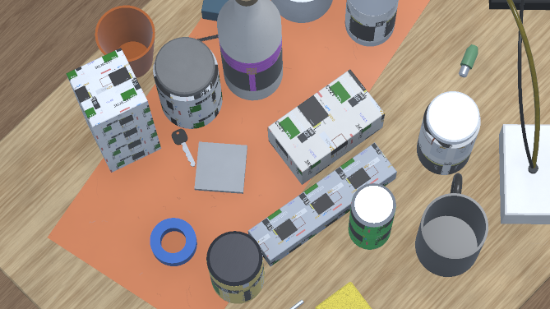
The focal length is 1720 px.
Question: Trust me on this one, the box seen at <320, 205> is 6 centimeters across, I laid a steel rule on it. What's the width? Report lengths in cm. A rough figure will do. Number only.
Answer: 6

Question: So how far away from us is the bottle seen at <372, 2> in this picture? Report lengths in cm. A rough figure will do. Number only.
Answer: 245

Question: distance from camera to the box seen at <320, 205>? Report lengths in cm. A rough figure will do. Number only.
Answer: 250

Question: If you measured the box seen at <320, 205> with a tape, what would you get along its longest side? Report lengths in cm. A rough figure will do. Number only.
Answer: 23

